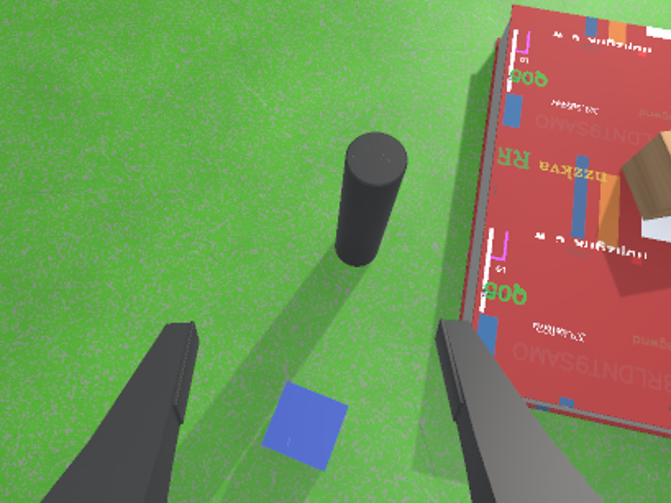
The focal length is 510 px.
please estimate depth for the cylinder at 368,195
The cylinder at 368,195 has a depth from the camera of 181 mm.
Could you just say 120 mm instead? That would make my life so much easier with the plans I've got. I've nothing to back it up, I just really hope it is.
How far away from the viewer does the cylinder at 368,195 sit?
The scene depth at the cylinder at 368,195 is 181 mm.
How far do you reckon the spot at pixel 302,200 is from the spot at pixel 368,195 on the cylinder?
Between the spot at pixel 368,195 on the cylinder and the spot at pixel 302,200, the distance is 86 mm.
